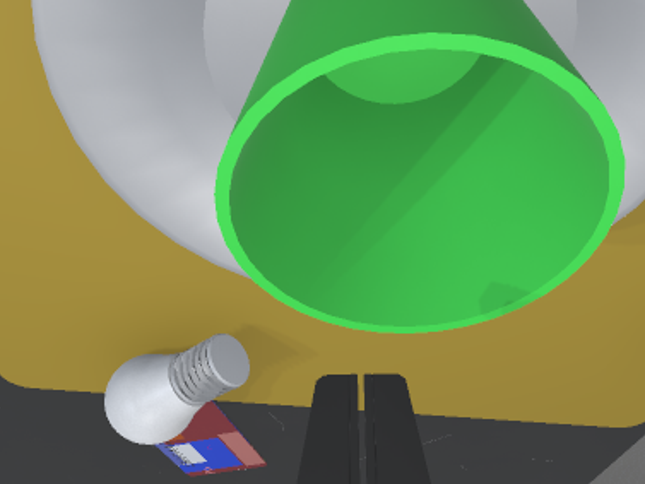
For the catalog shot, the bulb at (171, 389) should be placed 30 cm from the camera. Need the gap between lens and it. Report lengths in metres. The camera is 0.305 m from the bulb at (171, 389).
